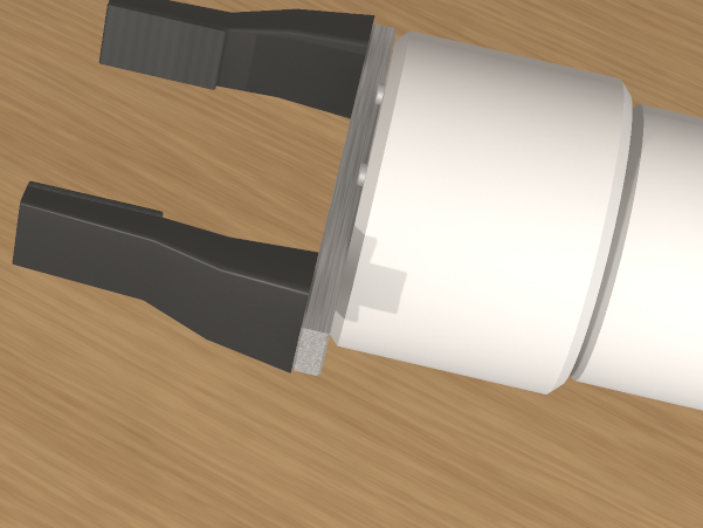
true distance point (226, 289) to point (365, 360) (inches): 54
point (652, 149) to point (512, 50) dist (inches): 61
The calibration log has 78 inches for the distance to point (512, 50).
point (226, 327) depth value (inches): 18
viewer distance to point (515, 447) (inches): 69
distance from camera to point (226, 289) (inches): 18
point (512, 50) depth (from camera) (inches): 78
